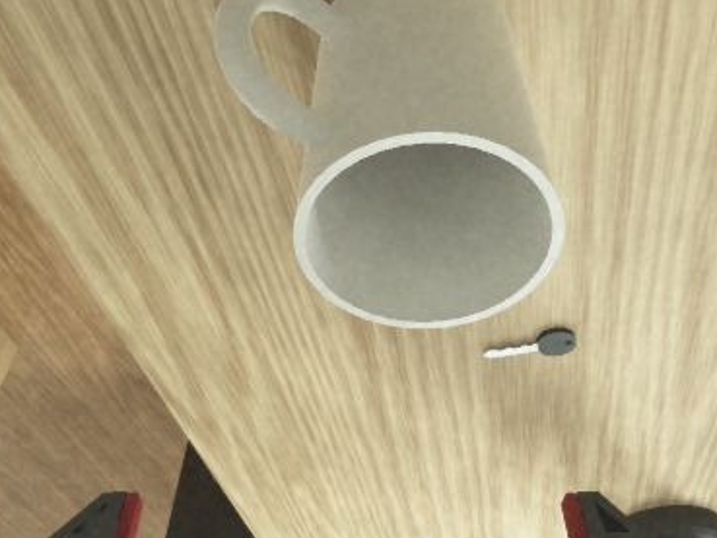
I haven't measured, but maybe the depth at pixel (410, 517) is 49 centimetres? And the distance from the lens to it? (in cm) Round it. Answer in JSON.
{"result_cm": 55}

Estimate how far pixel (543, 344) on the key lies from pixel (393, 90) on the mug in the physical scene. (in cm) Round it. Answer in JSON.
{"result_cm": 25}

